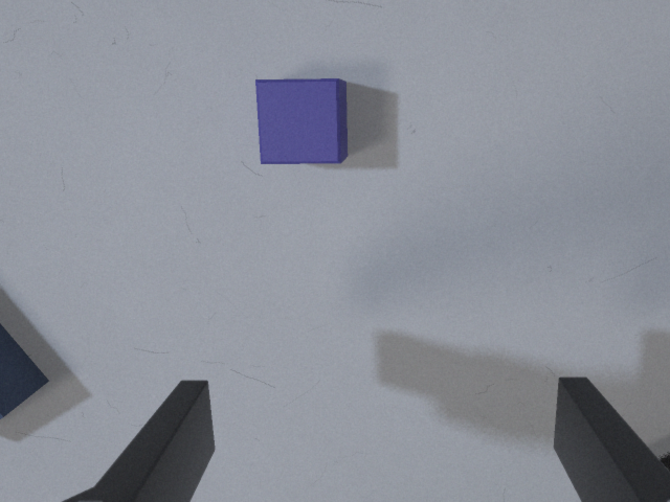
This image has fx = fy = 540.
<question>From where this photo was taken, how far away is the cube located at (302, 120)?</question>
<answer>Close to 16.9 centimeters.</answer>
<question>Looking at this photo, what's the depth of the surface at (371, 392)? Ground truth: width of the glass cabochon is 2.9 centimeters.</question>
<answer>Its depth is about 22.1 centimeters.</answer>
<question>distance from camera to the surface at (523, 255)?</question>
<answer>It's 19.8 centimeters away.</answer>
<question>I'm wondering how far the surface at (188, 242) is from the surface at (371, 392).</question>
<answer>roughly 9.4 centimeters</answer>
